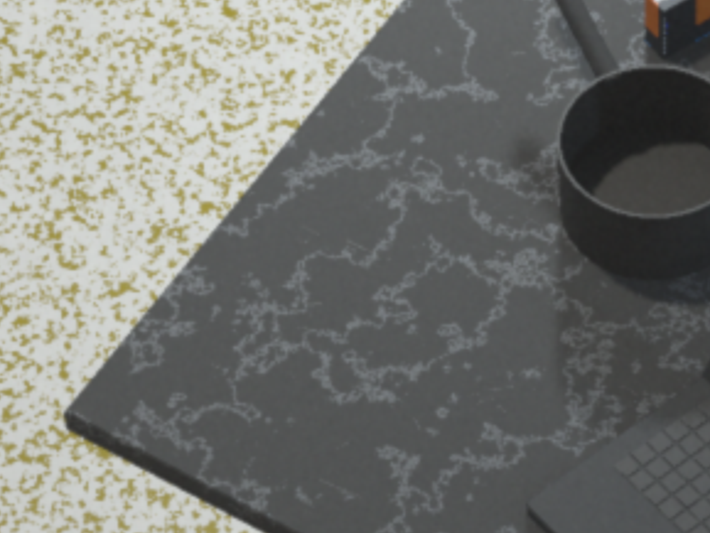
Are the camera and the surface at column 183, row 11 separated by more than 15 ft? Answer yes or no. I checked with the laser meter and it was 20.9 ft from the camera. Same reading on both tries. Yes
